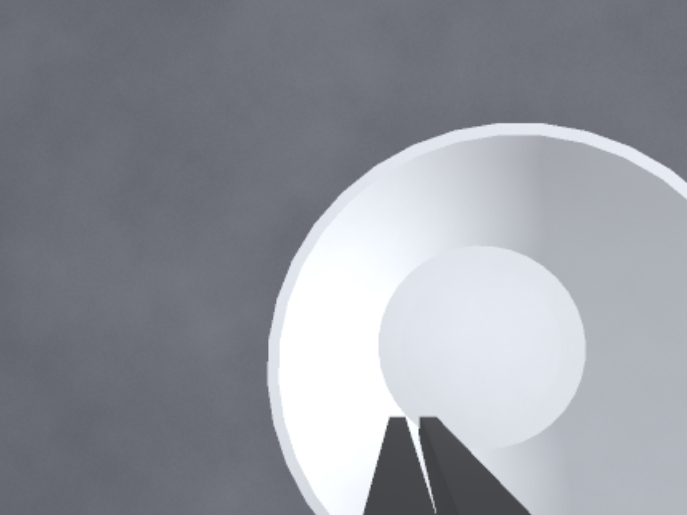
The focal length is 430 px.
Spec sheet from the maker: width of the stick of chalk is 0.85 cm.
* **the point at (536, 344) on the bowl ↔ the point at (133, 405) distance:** 13.9 cm
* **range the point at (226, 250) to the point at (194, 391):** 5.1 cm
